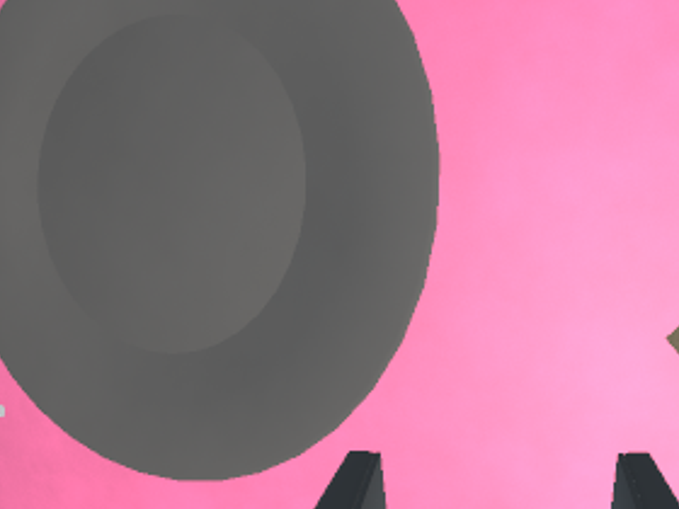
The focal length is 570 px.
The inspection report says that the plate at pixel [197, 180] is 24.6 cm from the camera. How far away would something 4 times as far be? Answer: 98.4 cm
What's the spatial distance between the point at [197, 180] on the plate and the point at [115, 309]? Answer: ~8 cm
